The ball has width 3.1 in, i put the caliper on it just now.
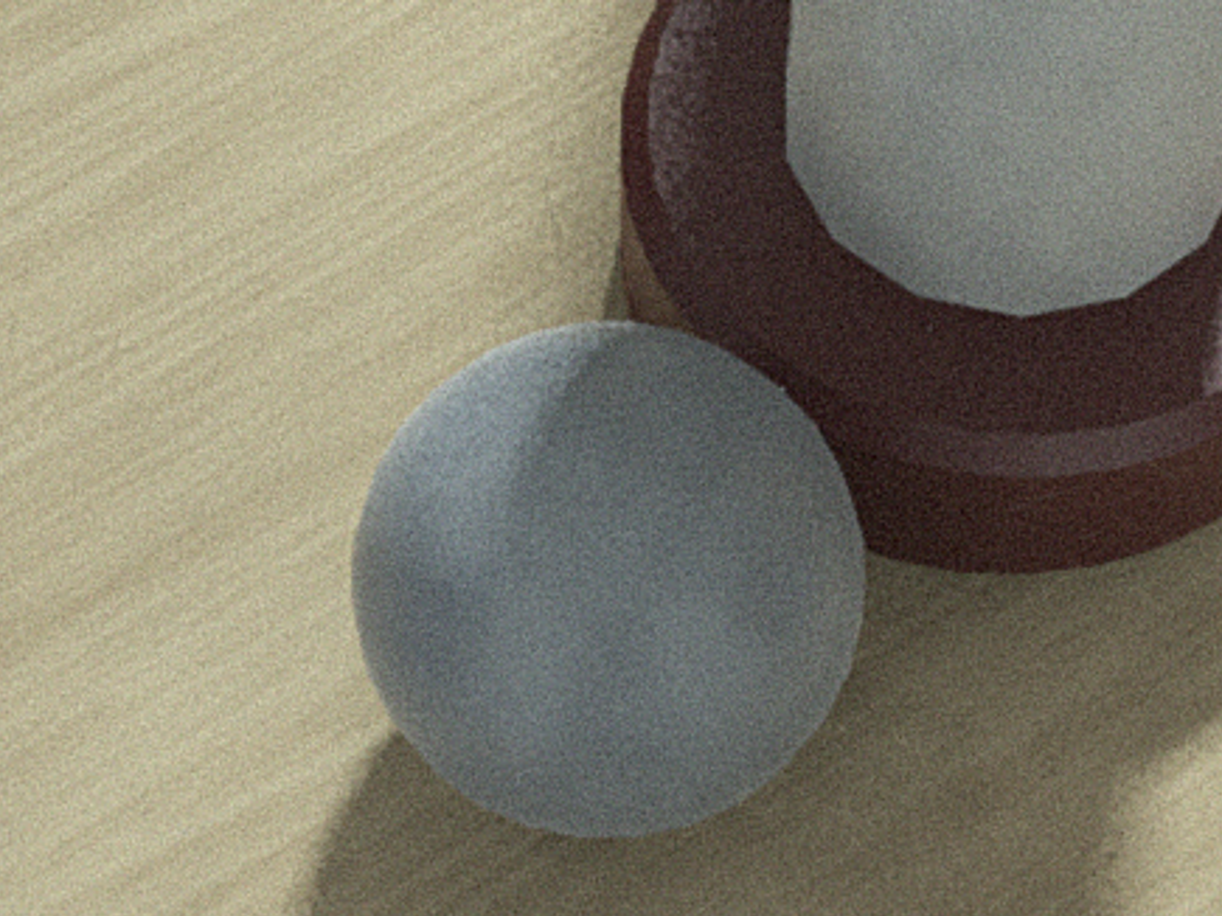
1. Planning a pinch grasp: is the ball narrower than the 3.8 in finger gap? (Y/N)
Y.
